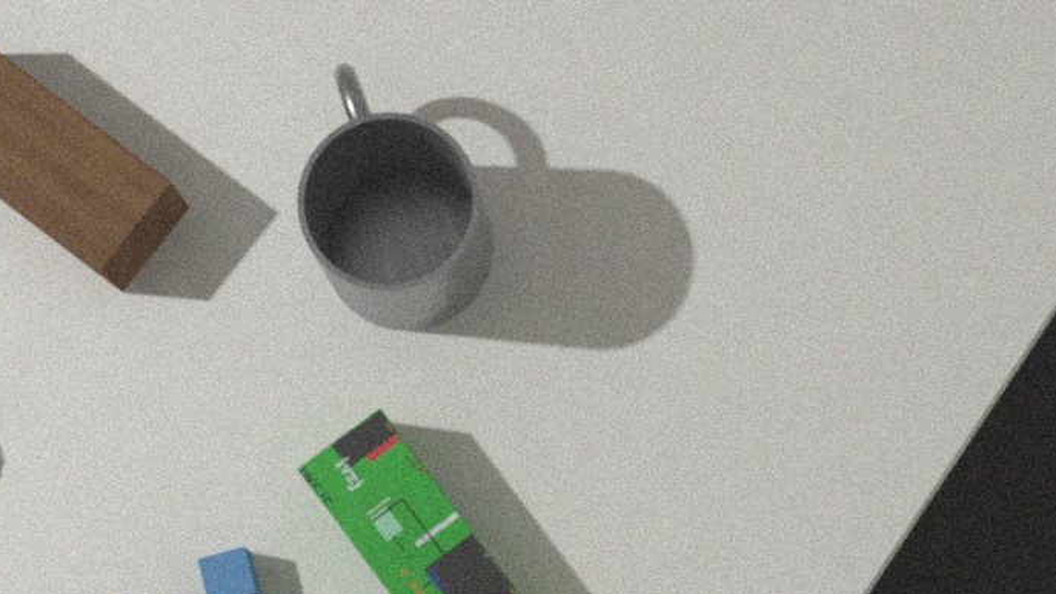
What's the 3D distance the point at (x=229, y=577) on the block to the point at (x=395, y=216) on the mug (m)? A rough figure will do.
Straight-line distance, the point at (x=229, y=577) on the block to the point at (x=395, y=216) on the mug: 0.2 metres.
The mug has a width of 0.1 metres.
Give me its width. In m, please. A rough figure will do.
The true width of the mug is 0.1 metres.
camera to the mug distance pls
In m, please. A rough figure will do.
Seen from the camera, the mug lies at a depth of 1.3 metres.
